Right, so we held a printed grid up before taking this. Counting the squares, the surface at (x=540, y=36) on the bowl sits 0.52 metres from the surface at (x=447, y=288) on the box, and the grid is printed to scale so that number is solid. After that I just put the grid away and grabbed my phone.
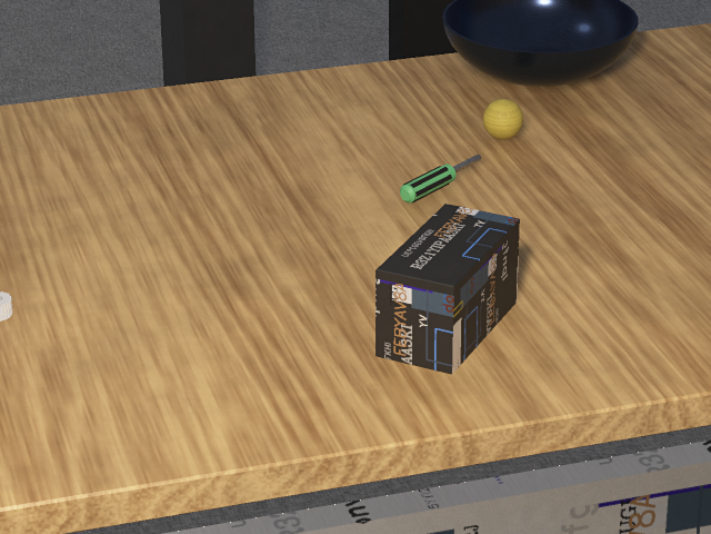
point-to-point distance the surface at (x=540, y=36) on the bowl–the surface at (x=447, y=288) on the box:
0.52 metres
